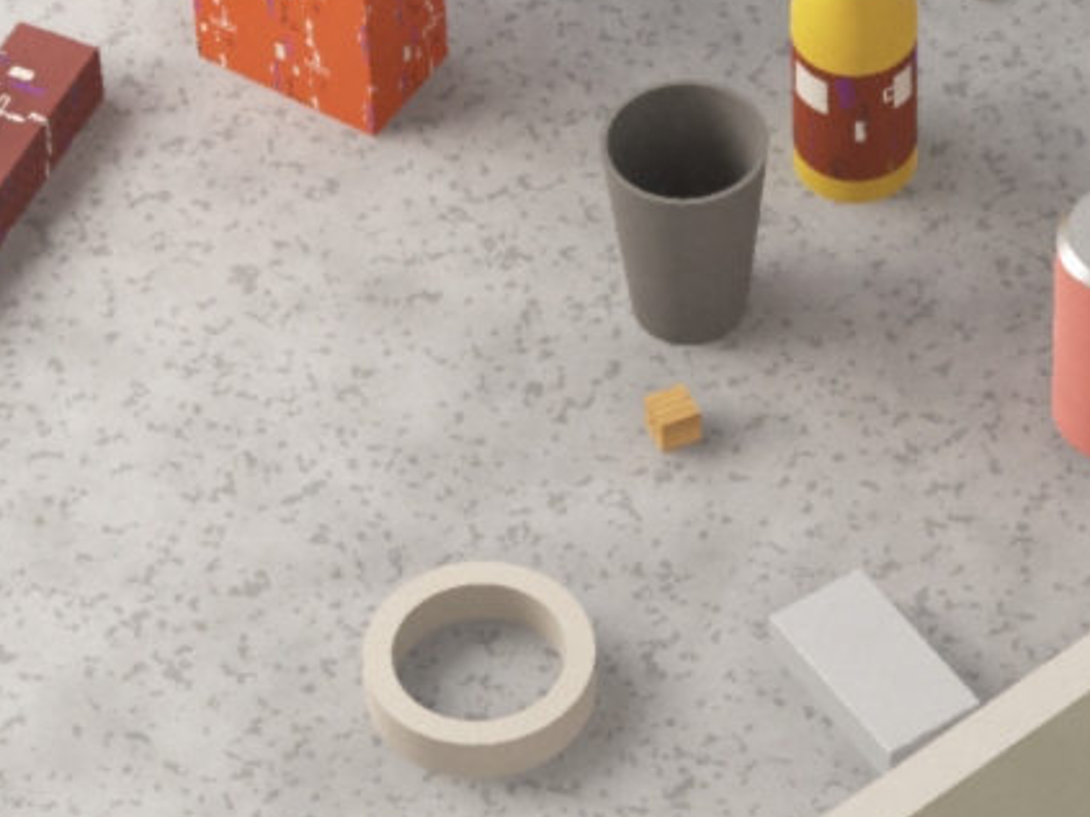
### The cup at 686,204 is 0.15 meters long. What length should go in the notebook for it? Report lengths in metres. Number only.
0.15

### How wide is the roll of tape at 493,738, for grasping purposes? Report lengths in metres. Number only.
0.12

